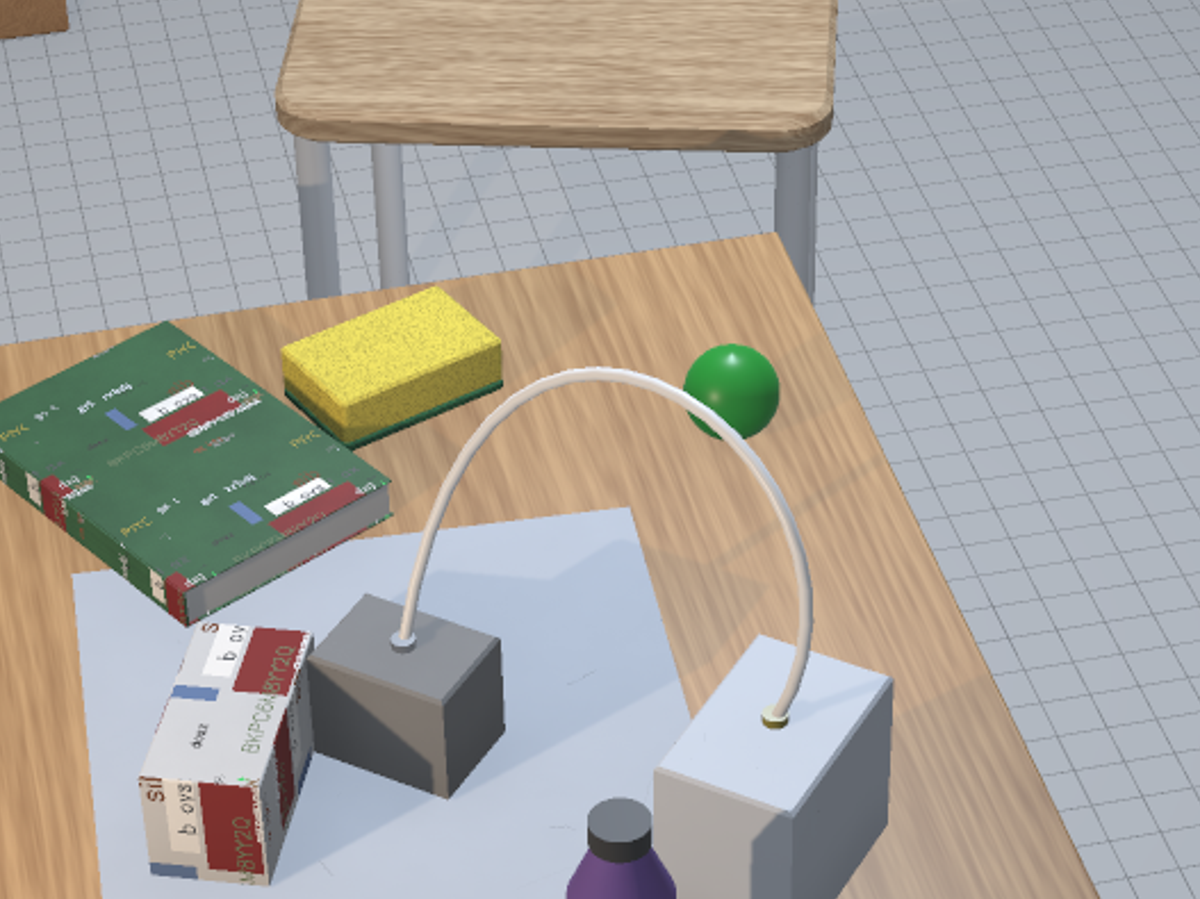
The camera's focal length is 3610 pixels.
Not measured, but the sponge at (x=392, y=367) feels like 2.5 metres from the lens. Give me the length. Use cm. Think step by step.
Distance from the camera ≈ 213.4 cm
Endpoints: (297, 406), (488, 330)
Span in pixels = √((488 - 297)² + (406 - 330)²) = 206 px
Physical span = distance from the camera × span in pixels / focal length = 213.4 × 206 / 3610 = 12.2 cm
